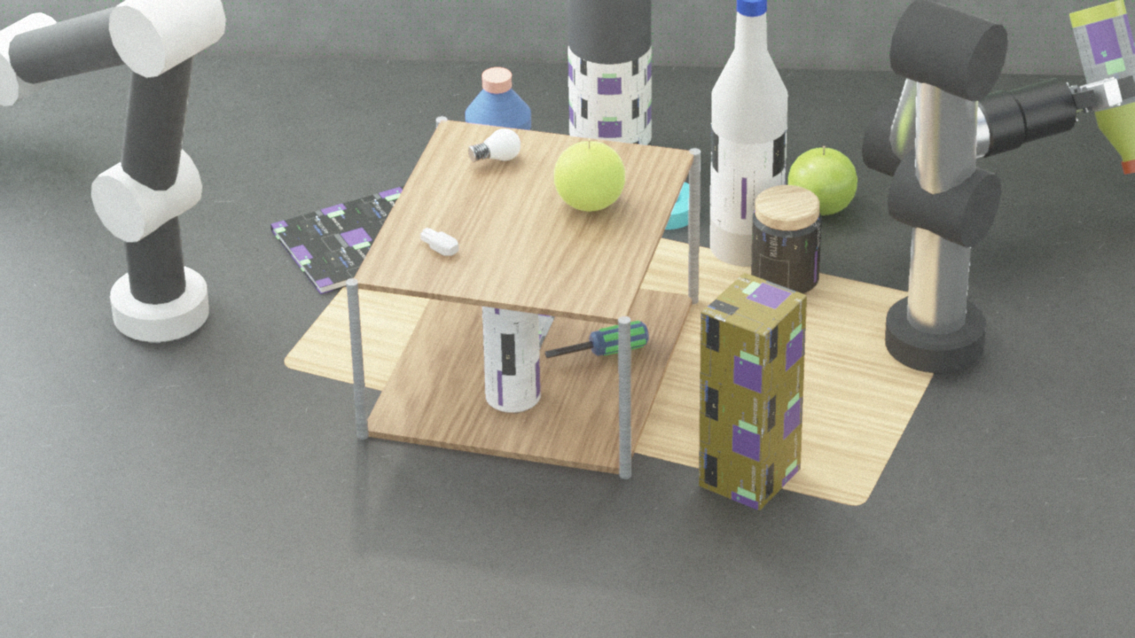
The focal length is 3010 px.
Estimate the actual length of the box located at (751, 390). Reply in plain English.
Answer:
Somewhere around 0.22 m.
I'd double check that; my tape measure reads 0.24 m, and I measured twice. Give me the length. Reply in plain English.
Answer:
That's given as 0.24 m.
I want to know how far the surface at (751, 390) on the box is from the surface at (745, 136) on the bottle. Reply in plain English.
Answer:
Straight line: 0.43 m.
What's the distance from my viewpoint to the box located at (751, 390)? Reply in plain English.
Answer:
The depth is 2.99 m.
